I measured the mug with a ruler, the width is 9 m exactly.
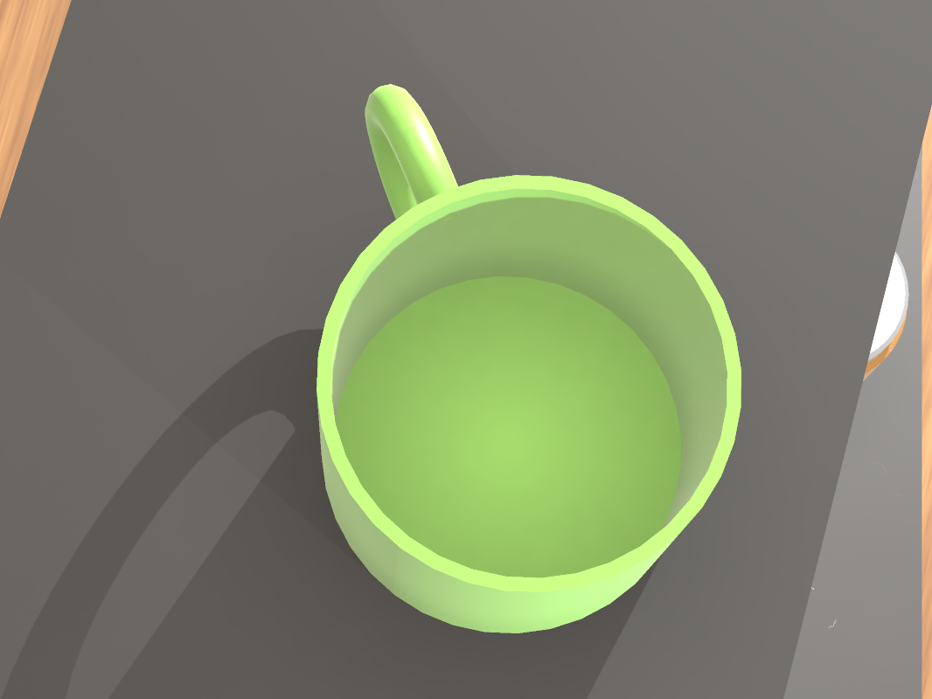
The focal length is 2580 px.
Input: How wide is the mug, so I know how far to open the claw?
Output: It looks closer to 9 cm, so I'd double-check that 9 m.
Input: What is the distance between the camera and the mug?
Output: That's 62.8 cm.
